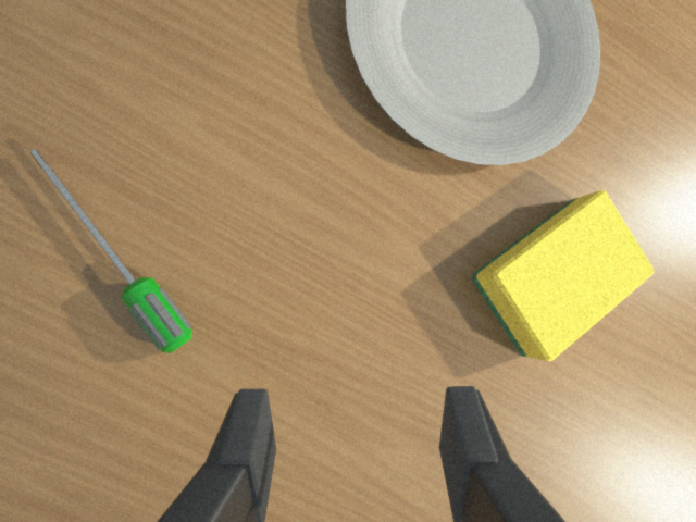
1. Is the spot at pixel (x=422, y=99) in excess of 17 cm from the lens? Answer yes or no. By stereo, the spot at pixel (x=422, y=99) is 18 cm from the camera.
yes
